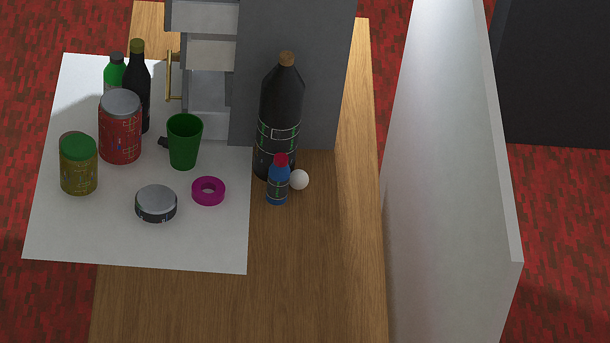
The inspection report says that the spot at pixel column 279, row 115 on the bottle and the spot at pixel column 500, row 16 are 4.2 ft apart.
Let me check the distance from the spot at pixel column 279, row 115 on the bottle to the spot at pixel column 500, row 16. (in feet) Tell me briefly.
Using the given value, 4.2 ft.
